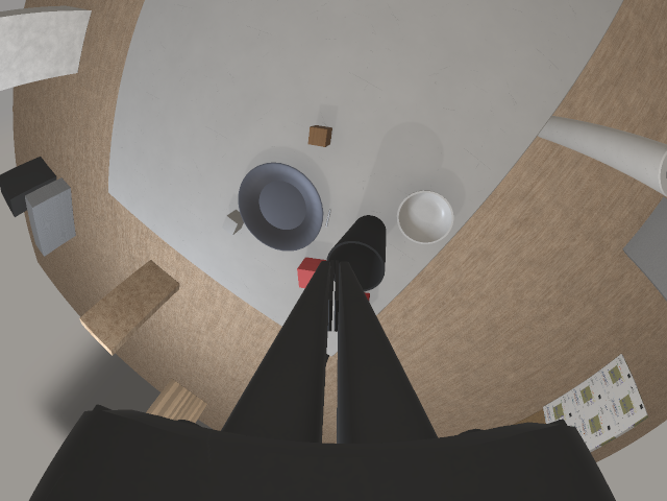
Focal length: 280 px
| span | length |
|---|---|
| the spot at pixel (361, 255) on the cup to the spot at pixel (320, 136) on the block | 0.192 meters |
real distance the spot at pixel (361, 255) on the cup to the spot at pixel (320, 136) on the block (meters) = 0.192
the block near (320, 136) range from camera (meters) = 0.378
